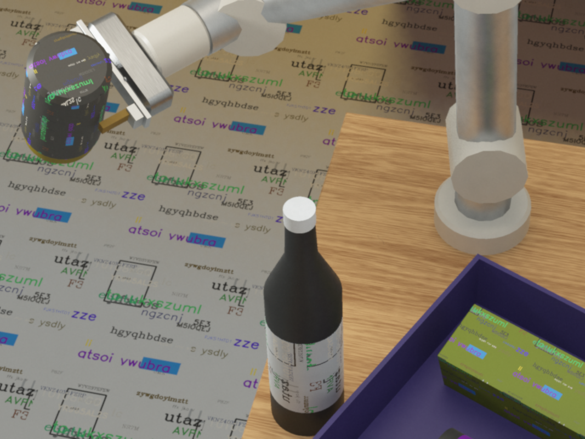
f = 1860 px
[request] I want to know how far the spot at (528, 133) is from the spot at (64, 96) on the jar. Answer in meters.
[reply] around 1.63m
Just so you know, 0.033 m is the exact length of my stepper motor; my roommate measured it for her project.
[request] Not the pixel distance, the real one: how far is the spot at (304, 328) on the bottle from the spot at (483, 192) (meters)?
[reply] around 0.32m
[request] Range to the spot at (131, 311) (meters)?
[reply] around 3.09m
